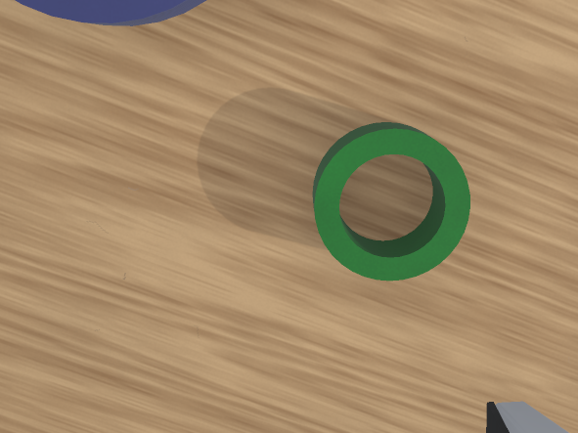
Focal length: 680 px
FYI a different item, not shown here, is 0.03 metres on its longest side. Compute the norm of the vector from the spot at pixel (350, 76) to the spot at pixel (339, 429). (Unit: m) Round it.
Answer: 0.12 metres
